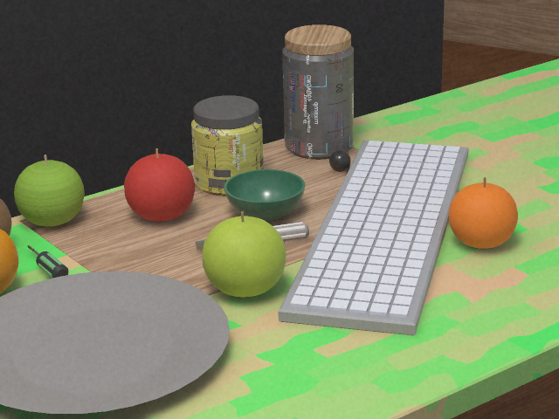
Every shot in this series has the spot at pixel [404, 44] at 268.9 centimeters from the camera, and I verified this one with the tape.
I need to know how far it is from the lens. 268.9 centimeters.
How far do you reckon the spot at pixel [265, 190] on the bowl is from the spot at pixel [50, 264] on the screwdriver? 34.4 centimeters.
